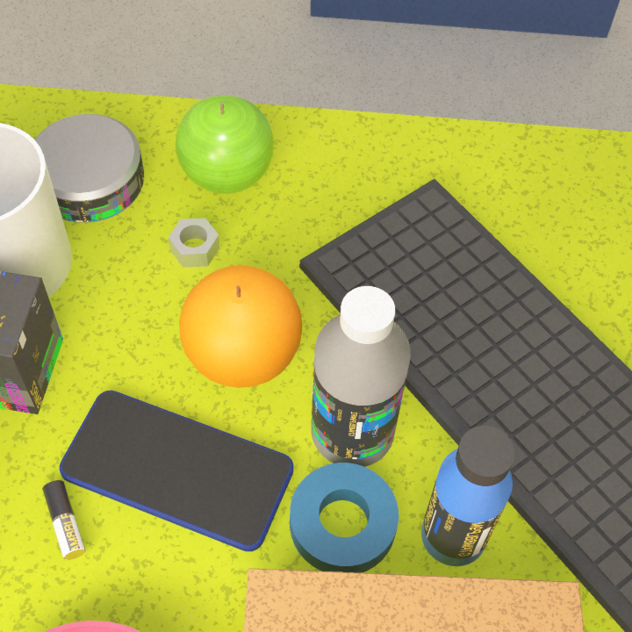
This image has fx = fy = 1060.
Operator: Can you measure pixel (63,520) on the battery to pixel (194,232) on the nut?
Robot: 23.9 cm
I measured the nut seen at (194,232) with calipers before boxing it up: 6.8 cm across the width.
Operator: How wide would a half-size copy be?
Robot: 3.4 cm
